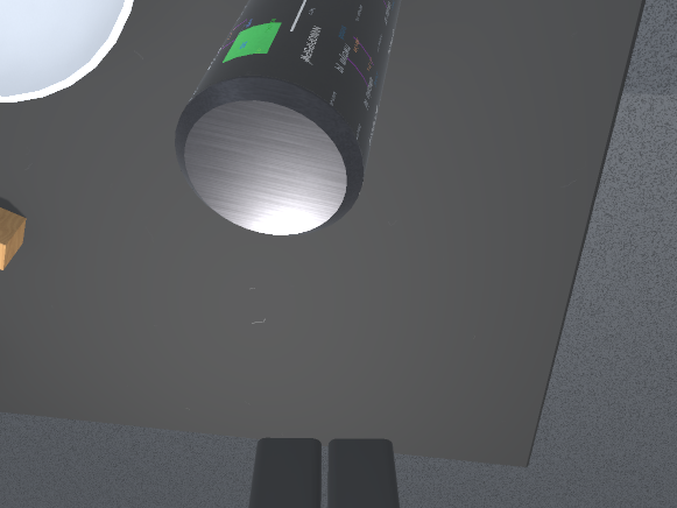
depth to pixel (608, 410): 1.55 m
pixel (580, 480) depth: 1.79 m
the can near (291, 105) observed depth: 0.16 m
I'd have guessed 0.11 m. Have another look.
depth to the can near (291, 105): 0.16 m
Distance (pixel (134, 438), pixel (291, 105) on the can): 2.07 m
